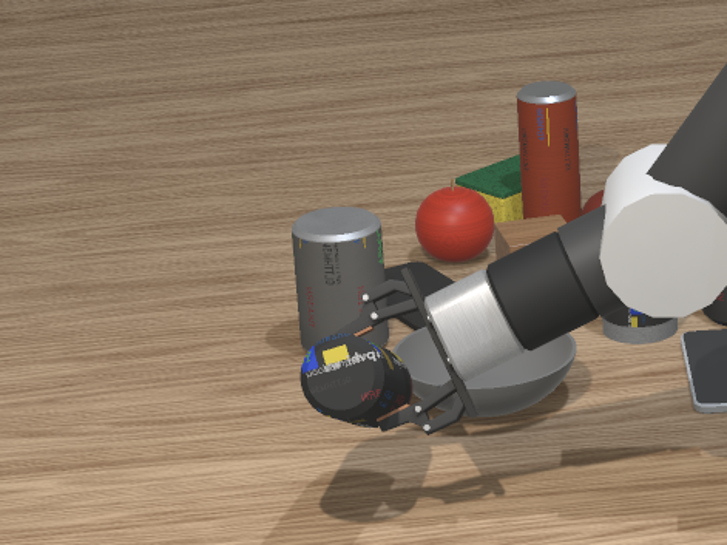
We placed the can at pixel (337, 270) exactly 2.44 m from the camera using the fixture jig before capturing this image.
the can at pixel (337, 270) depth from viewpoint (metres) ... 2.44
